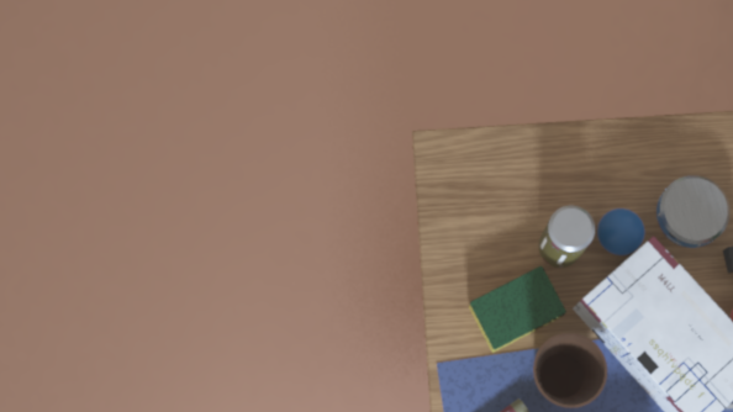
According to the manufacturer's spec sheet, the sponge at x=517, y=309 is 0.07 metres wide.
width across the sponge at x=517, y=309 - 0.07 metres
